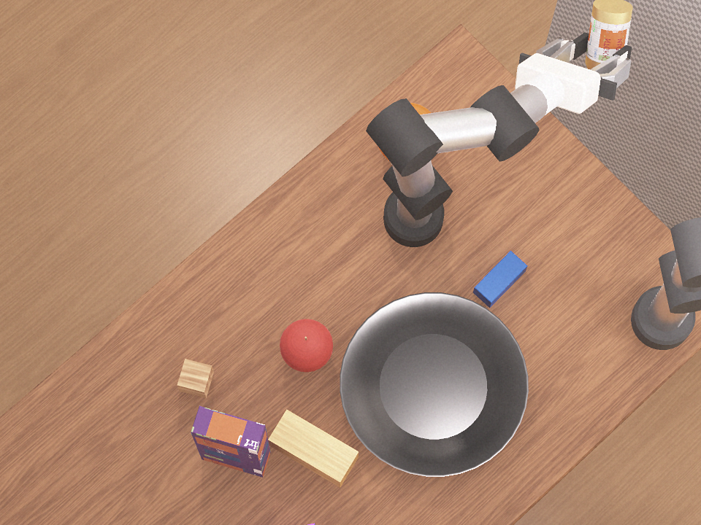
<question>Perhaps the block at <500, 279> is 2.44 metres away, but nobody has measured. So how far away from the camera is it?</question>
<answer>The camera sees the block at <500, 279> at a depth of 2.3 metres.</answer>
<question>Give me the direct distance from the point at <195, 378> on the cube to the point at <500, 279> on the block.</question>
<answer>A string stretched from the point at <195, 378> on the cube to the point at <500, 279> on the block would measure 0.41 metres.</answer>
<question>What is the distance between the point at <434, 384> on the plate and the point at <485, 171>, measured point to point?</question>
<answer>The segment joining the point at <434, 384> on the plate and the point at <485, 171> has a length of 0.3 metres.</answer>
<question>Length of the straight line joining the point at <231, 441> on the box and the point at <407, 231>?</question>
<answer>The Euclidean distance from the point at <231, 441> on the box to the point at <407, 231> measures 0.4 metres.</answer>
